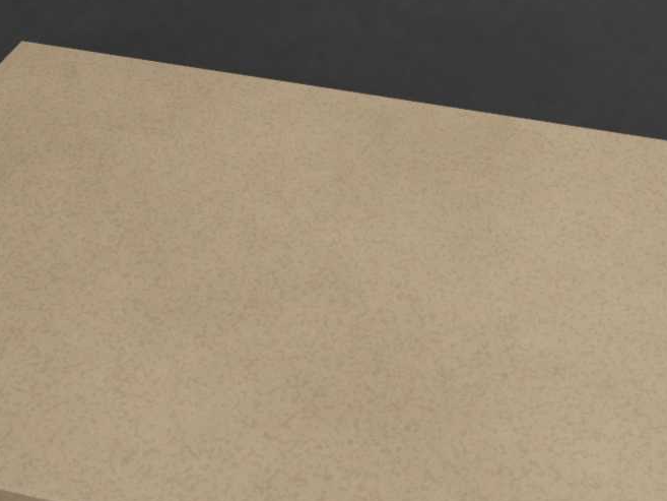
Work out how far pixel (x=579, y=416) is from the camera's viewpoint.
0.172 m.

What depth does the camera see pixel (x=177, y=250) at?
0.204 m.

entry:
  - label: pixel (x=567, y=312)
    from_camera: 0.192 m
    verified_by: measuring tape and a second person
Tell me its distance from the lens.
0.192 m.

